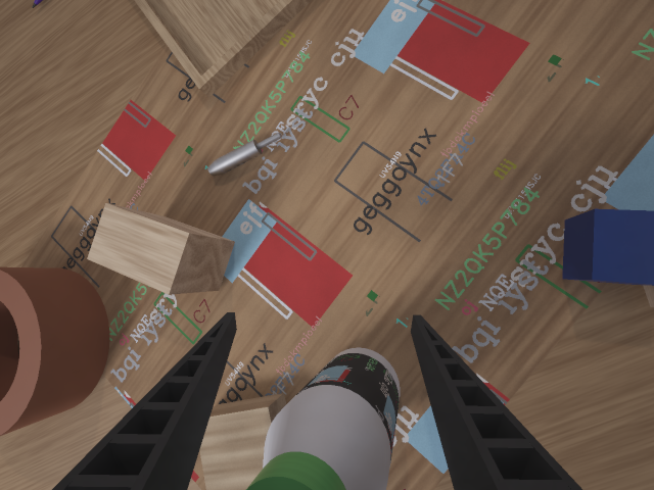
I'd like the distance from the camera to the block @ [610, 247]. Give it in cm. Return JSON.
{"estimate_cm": 14.9}
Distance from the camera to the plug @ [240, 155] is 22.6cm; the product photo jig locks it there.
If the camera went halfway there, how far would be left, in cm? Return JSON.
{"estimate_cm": 11.3}
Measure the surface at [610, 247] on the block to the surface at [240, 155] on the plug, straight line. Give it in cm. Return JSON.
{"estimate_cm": 20.7}
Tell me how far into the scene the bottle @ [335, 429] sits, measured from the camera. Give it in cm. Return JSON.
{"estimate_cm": 11.1}
